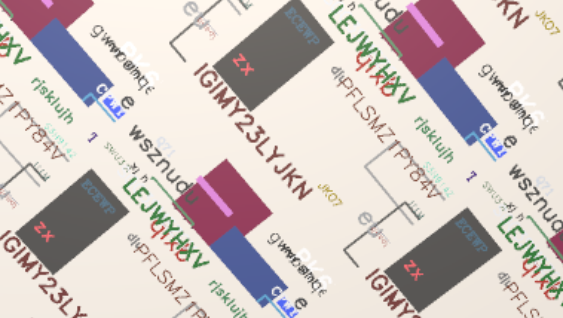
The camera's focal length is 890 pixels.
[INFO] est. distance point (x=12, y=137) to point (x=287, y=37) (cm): 7.7
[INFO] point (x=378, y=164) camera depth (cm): 23.1
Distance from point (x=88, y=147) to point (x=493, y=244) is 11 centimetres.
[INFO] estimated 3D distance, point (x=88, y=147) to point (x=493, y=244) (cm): 11
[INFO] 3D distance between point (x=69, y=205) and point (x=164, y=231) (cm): 2.6
